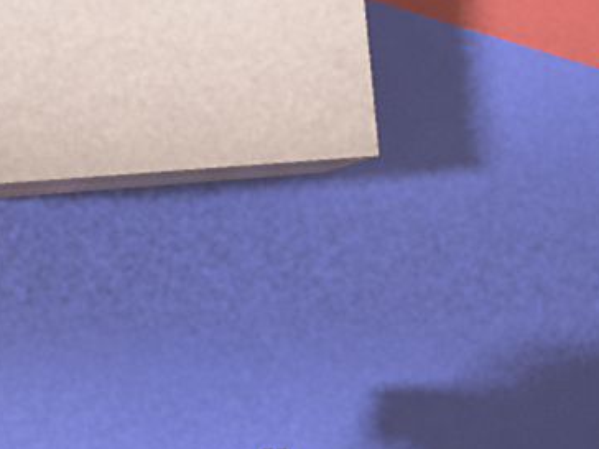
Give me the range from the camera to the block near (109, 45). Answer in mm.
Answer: 98 mm
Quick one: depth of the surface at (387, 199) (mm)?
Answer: 151 mm
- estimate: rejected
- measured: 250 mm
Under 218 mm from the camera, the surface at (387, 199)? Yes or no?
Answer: no
